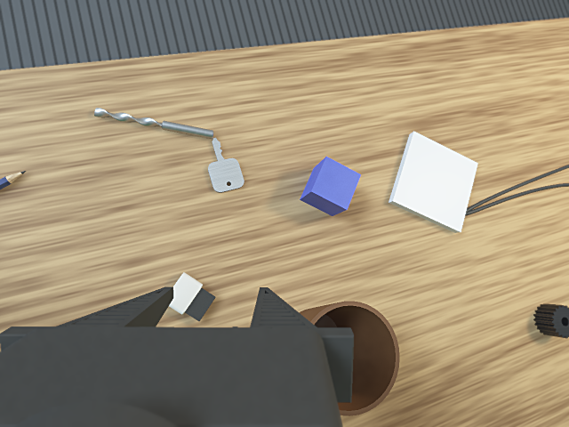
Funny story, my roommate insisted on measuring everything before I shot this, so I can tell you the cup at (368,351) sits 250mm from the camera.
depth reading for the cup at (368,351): 250mm
